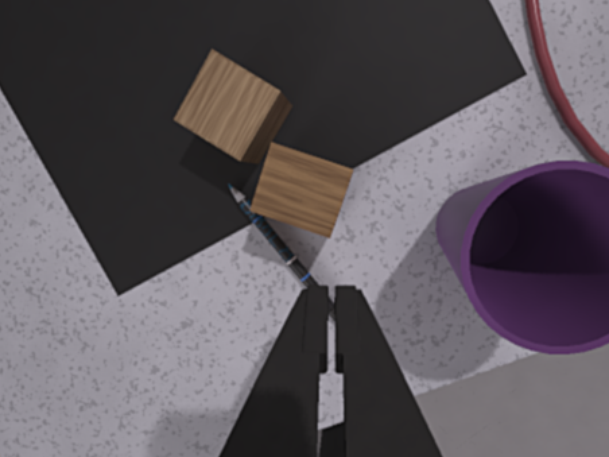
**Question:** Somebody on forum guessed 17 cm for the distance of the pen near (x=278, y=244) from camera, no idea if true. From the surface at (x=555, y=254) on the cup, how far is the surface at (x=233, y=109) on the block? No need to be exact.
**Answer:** approx. 17 cm

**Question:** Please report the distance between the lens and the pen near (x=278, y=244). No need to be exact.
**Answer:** approx. 22 cm

